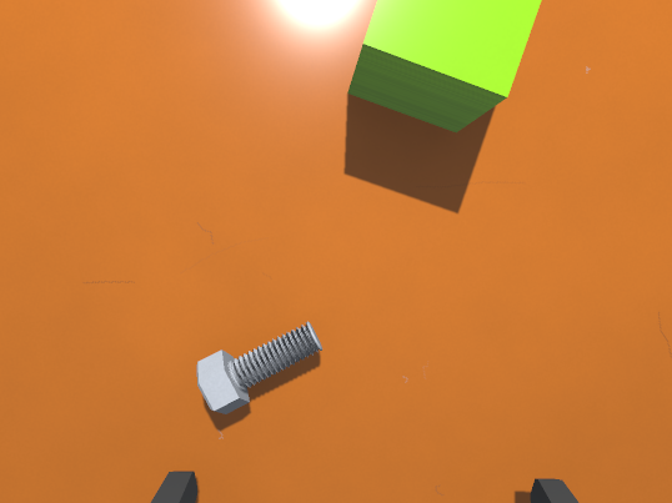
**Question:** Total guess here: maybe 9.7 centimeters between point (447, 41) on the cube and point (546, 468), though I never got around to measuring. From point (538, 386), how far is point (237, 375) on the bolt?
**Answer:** Just about 9.7 centimeters.

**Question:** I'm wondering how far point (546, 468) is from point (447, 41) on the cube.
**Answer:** Around 13.5 centimeters.

